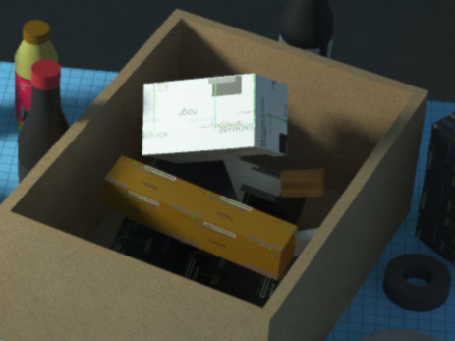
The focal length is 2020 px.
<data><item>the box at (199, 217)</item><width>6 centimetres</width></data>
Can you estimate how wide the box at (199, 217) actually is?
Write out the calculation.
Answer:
Physical span ~ 6.0 cm (your figure)
There's nothing to calculate: the width is 6.0 cm.
